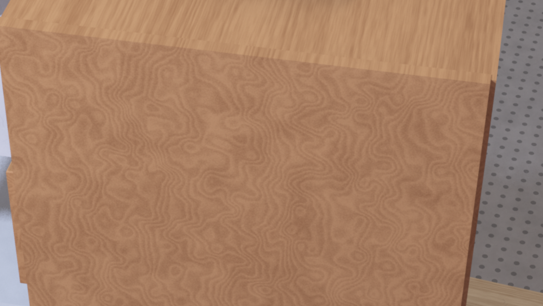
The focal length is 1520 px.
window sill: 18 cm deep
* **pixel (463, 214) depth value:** 100 cm
